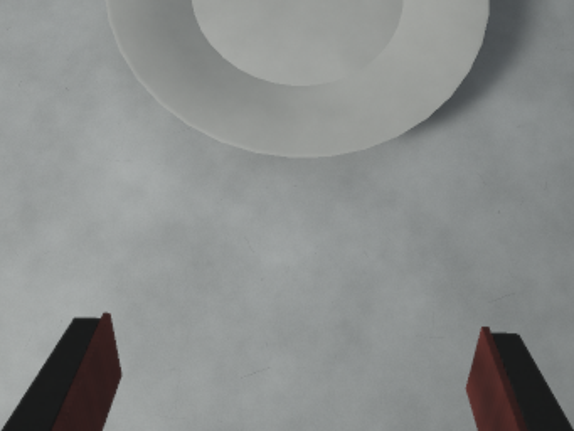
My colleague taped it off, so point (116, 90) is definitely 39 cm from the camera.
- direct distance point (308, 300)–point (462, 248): 10.9 cm
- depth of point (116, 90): 39 cm
